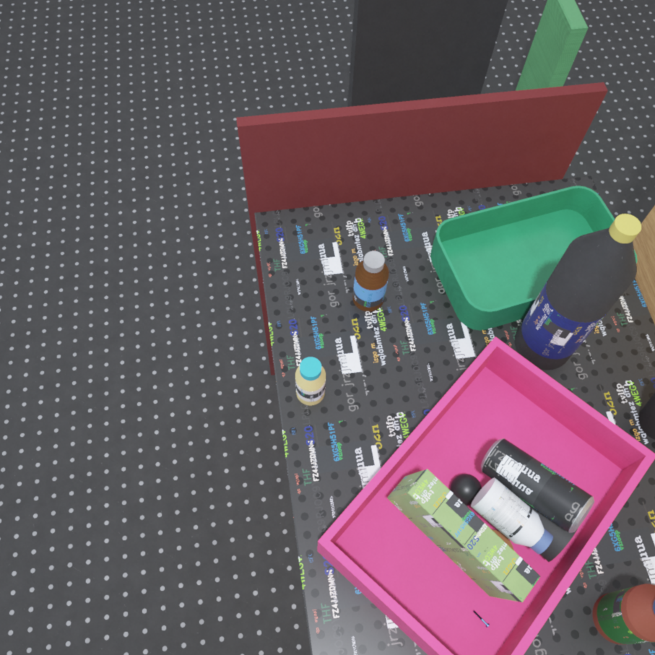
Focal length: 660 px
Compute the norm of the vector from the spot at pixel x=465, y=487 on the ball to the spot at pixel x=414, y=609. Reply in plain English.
About 6.6 inches.
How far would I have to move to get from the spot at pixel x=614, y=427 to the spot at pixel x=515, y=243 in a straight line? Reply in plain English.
About 14.3 inches.
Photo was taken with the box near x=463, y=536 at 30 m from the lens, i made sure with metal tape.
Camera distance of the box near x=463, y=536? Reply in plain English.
I think there's been a mix-up: it looks like 29.9 inches, not 30 m.
